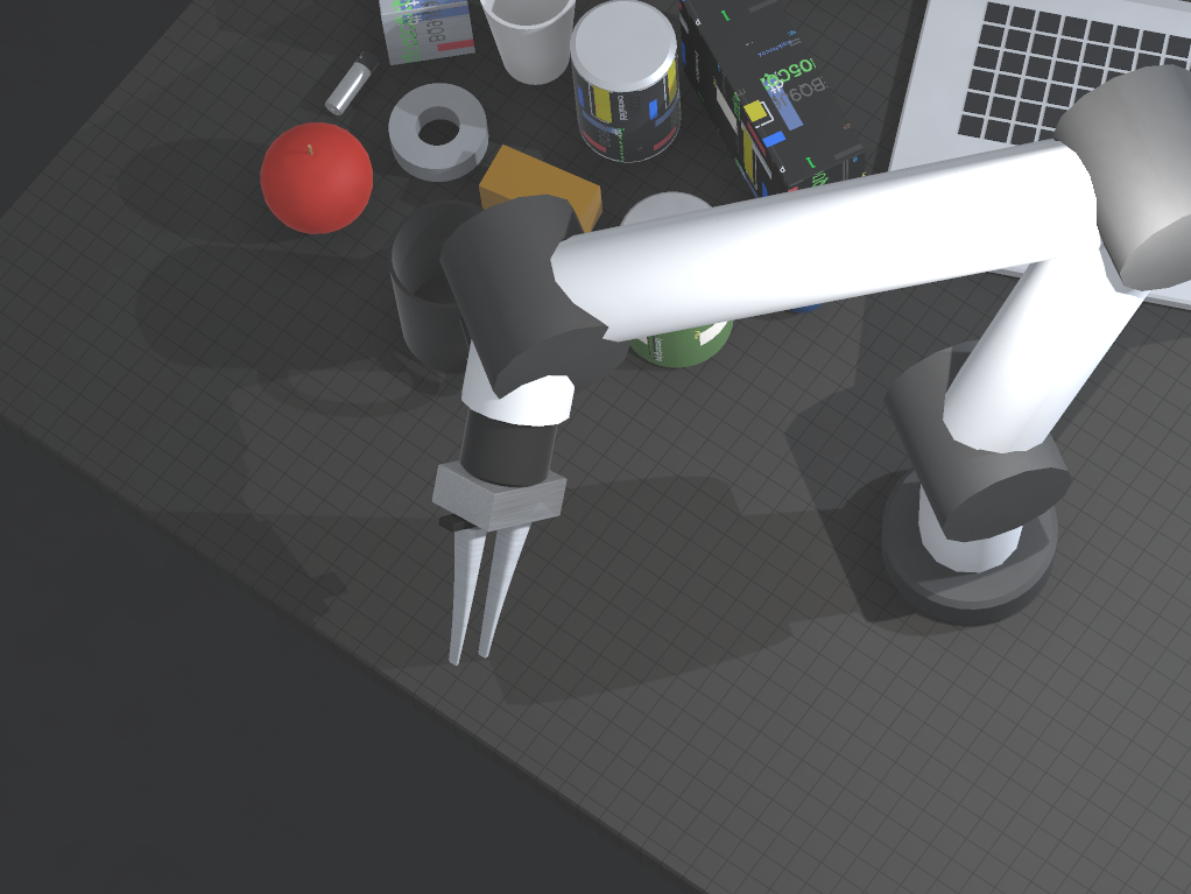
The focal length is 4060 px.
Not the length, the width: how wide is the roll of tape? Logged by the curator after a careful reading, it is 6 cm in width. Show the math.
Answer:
Actual size = 6.0 cm (your figure)
There's nothing to calculate: the width is 6.0 cm.
